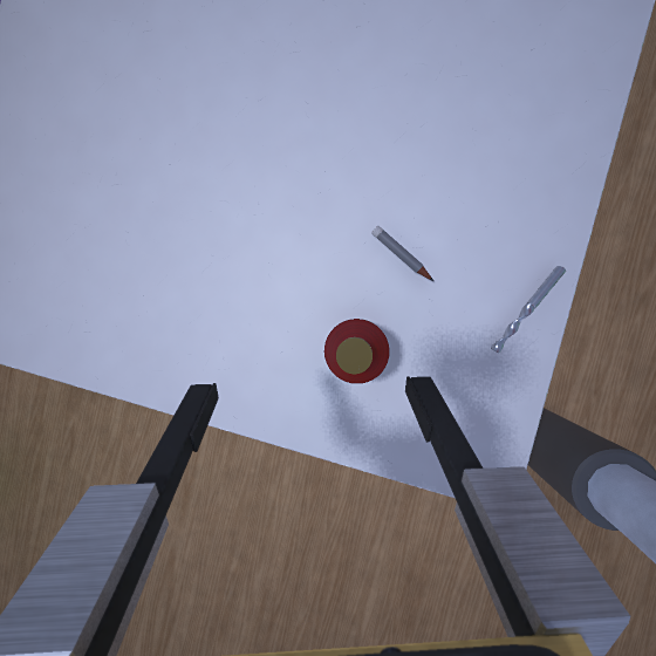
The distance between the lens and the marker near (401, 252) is 39.2 cm.
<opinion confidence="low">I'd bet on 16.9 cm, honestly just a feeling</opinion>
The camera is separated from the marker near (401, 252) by 39.2 cm.
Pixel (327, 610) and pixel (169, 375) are 127.1 cm apart.
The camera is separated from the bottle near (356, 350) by 27.3 cm.
